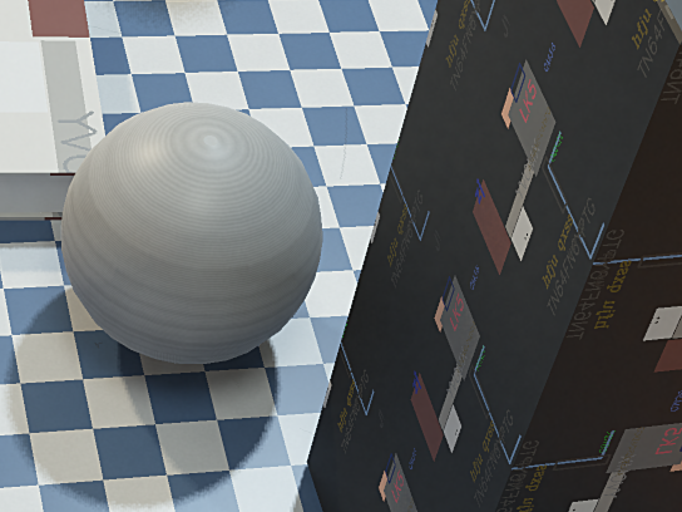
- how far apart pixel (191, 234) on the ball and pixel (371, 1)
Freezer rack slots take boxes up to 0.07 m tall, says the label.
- Roughly 0.156 m.
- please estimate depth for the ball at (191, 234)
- The ball at (191, 234) sits about 0.454 m away.
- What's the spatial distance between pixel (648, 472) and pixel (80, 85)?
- Roughly 0.198 m in a straight line.
